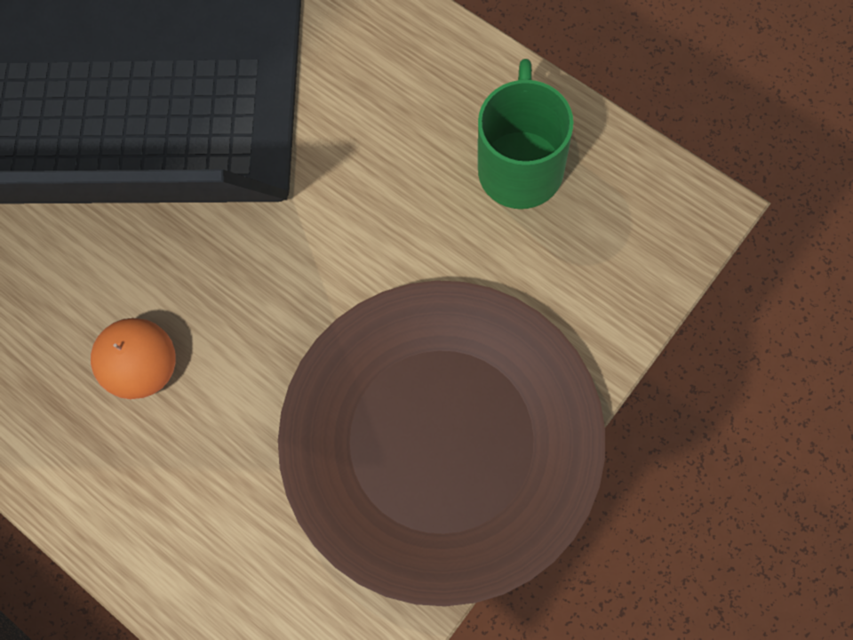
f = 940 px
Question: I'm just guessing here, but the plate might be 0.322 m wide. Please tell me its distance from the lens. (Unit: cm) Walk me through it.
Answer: Physical size ~ 24.8 cm
Endpoints: (278, 443), (604, 443)
Size in pixels = 604 - 278 = 326 px
Depth = focal length * physical size / size in pixels = 940 * 24.8 / 326 = 71.5 cm
